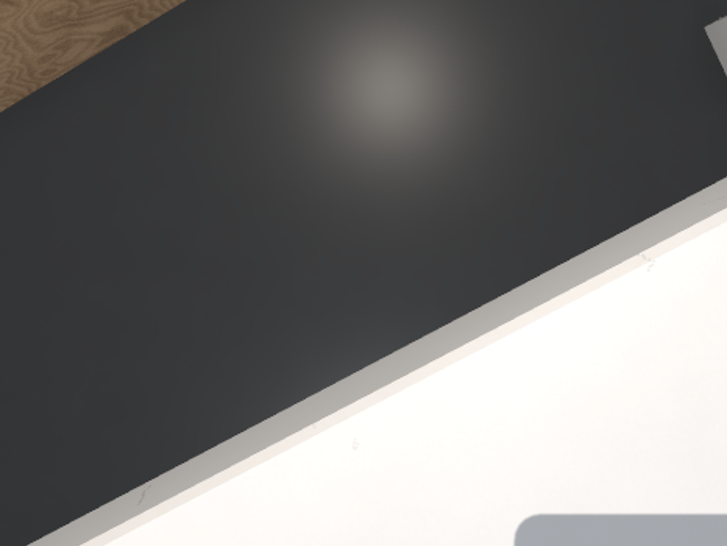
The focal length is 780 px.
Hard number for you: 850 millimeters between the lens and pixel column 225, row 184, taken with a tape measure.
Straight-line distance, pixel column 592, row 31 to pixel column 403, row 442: 736 millimeters.
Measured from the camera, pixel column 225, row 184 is 850 millimeters away.
